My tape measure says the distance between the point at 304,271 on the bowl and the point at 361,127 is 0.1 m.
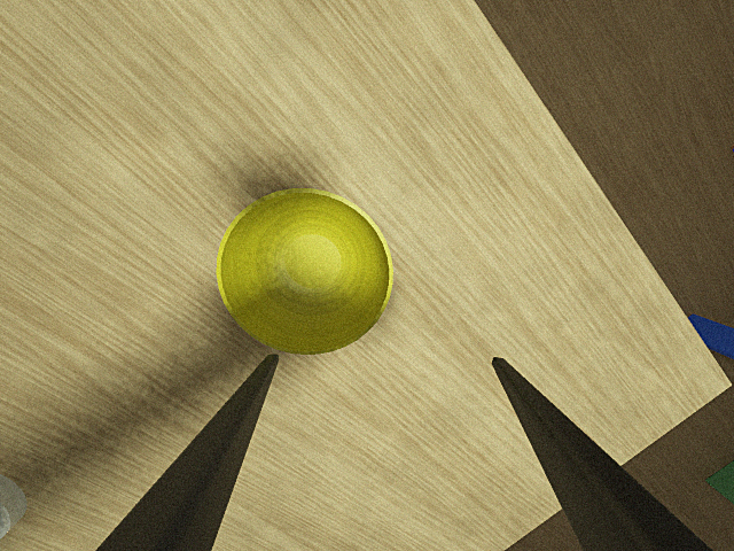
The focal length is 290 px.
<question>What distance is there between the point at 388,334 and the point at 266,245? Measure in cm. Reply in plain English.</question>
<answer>Straight-line distance, the point at 388,334 to the point at 266,245: 11.1 centimeters.</answer>
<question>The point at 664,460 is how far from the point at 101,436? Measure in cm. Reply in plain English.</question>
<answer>As the crow flies, the point at 101,436 to the point at 664,460 is 199 centimeters.</answer>
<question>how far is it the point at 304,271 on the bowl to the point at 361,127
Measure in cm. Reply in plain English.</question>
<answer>The direct distance between the point at 304,271 on the bowl and the point at 361,127 works out to 10 centimeters.</answer>
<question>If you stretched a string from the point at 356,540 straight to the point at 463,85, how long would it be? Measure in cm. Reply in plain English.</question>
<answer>Between the point at 356,540 and the point at 463,85, the distance is 40.3 centimeters.</answer>
